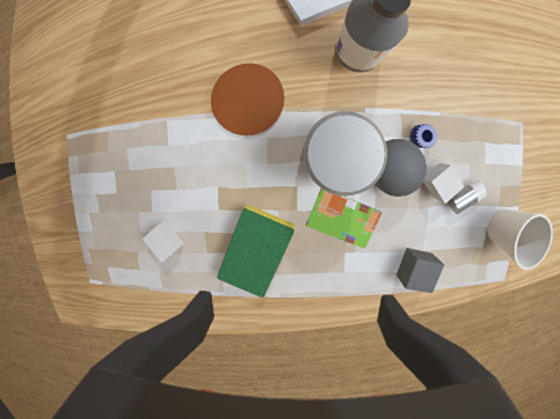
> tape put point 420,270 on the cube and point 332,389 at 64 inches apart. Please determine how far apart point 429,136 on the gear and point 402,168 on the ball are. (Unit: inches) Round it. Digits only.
4
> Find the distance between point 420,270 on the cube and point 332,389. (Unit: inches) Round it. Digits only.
64
